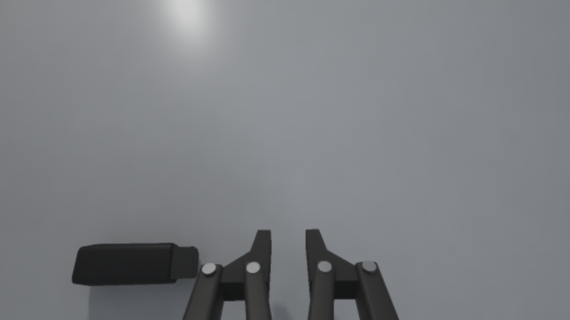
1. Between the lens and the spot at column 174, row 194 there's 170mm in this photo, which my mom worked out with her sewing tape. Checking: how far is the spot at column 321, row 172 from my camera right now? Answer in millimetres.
about 184mm
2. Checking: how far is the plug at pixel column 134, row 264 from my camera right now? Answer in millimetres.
about 137mm
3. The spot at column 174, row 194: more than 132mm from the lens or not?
yep
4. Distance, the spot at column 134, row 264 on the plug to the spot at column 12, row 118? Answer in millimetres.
about 126mm
